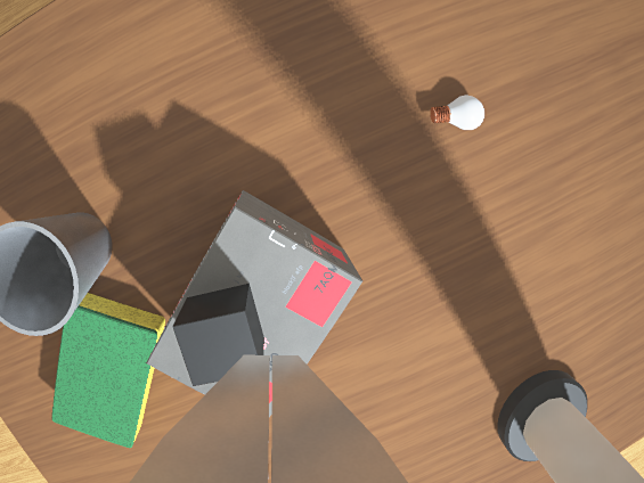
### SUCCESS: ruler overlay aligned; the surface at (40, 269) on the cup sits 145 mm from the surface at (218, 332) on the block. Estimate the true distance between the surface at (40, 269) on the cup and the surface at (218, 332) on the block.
145 mm

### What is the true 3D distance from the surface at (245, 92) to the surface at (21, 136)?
~151 mm

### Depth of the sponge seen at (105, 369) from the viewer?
~283 mm

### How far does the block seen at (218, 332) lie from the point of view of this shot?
~201 mm

